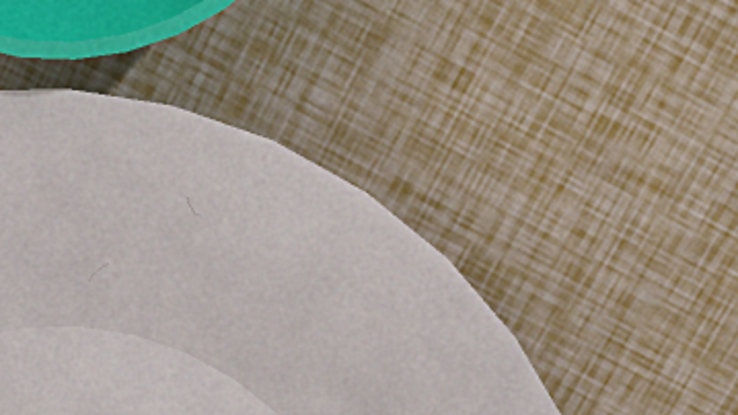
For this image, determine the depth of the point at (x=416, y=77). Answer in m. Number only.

0.198

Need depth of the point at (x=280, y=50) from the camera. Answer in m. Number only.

0.197

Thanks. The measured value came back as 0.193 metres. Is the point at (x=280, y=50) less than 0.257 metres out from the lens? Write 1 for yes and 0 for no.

1

